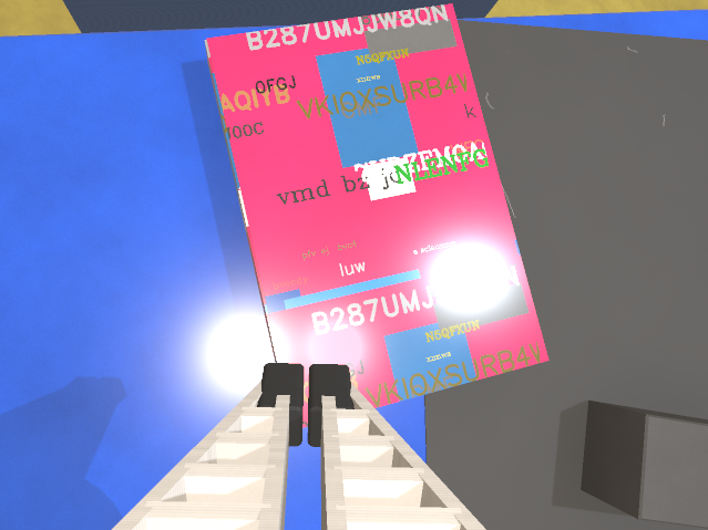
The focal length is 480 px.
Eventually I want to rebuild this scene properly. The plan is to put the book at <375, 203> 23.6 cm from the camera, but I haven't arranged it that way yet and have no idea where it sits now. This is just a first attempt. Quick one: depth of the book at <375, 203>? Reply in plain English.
The camera sees the book at <375, 203> at a depth of 21 cm.

